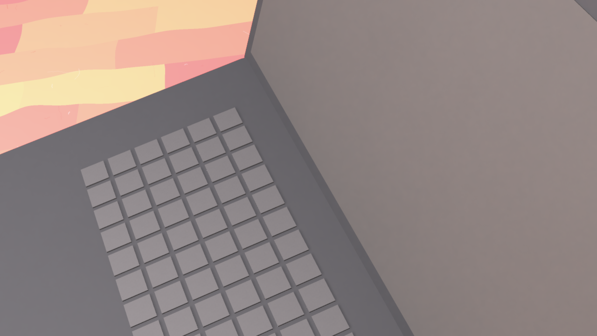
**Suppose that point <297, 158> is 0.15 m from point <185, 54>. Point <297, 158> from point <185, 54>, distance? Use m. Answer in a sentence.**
That's given as 0.15 m.

